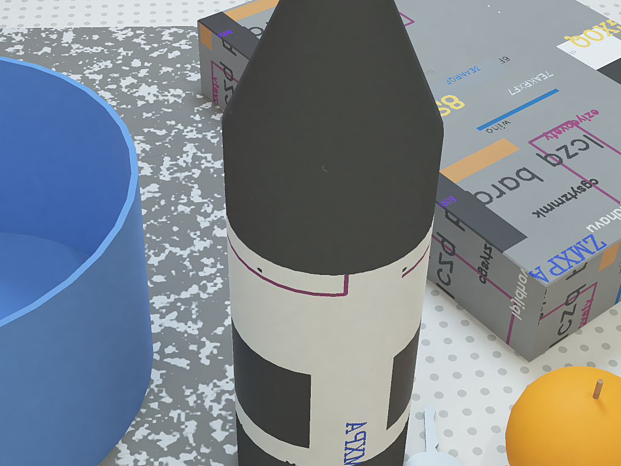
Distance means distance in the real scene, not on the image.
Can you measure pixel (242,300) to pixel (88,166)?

Approximately 172 mm

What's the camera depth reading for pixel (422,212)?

Approximately 366 mm

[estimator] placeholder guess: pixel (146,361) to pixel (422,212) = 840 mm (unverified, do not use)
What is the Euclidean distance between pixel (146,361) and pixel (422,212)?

Approximately 195 mm

